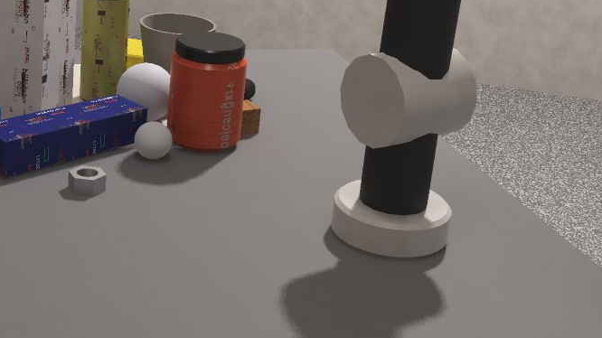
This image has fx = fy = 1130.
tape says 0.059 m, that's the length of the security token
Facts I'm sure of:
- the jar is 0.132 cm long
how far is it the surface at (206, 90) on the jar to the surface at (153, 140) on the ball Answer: Straight line: 0.077 m.
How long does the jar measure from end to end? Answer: Roughly 0.132 m. The 0.132 cm figure must have the wrong number or unit.
